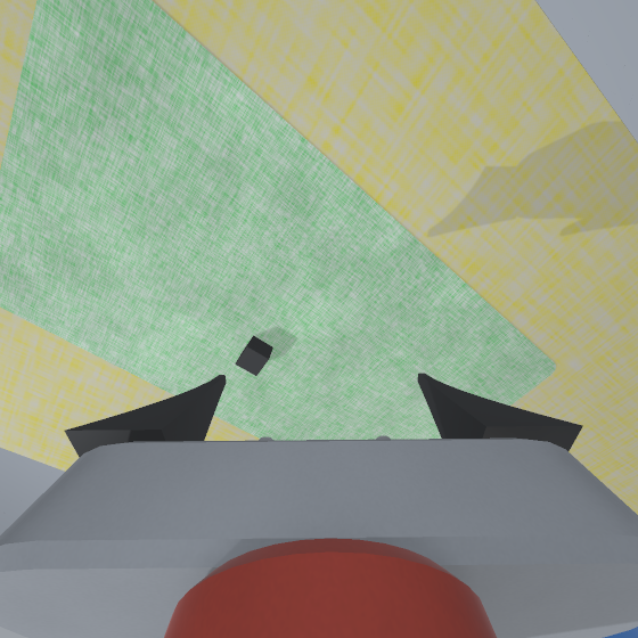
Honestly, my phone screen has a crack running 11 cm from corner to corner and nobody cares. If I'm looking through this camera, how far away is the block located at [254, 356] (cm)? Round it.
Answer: 23 cm
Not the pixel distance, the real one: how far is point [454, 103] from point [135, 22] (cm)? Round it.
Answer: 23 cm
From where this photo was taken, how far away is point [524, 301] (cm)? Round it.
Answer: 24 cm
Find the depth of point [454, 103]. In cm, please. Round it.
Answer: 18 cm
